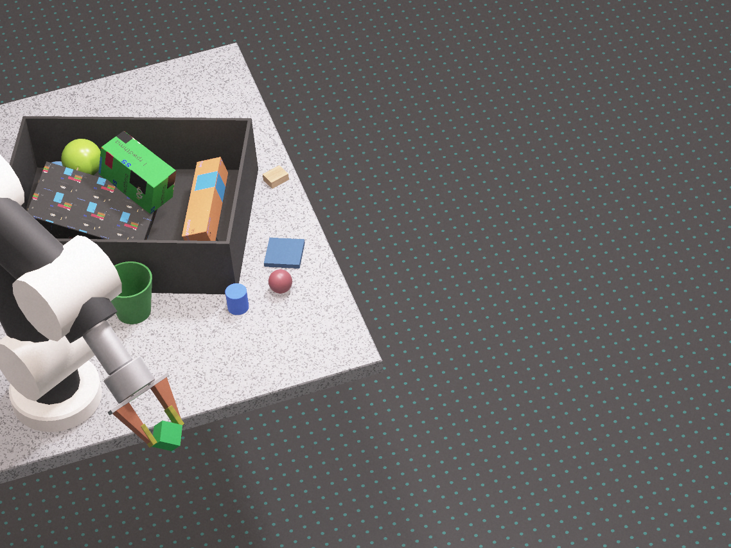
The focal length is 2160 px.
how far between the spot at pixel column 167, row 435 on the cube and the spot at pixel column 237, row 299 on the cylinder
~39 centimeters

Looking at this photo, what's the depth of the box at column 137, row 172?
~357 centimeters

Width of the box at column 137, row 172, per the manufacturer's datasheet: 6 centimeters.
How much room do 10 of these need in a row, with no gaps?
60 centimeters

